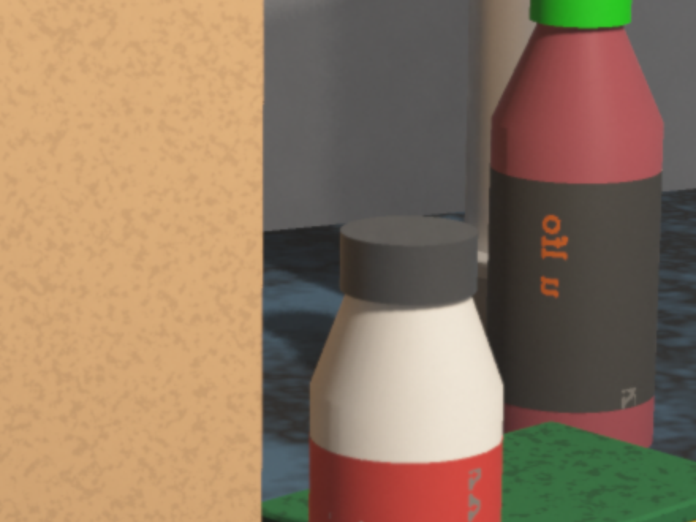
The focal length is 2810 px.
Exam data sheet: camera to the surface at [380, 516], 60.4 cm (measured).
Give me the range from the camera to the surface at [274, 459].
about 83 cm
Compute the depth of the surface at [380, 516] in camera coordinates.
60.4 cm
